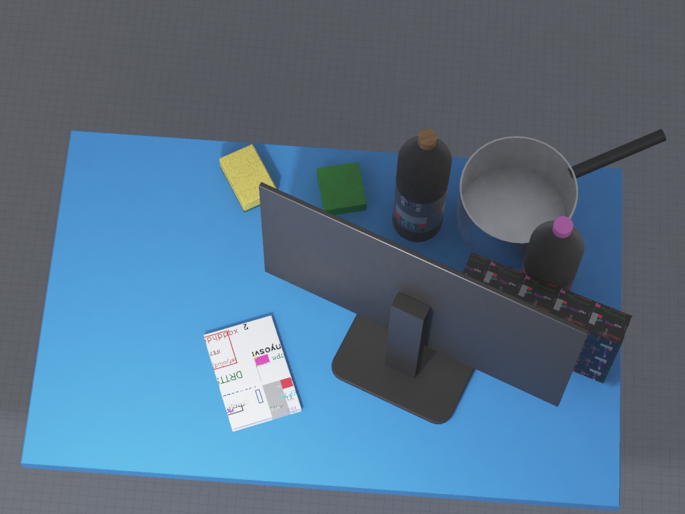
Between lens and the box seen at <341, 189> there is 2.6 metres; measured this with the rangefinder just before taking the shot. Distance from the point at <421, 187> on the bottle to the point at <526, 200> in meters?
0.26 meters
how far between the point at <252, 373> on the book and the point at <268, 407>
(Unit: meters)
0.06 meters
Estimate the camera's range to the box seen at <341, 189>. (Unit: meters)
2.6 meters
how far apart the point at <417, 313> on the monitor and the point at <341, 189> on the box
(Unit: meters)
0.38 meters
